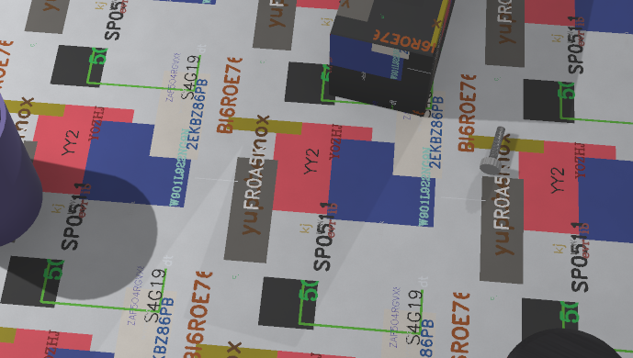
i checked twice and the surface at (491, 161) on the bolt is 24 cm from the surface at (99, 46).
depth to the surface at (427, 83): 63 cm
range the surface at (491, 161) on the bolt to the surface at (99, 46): 24 cm
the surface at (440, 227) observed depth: 62.9 cm
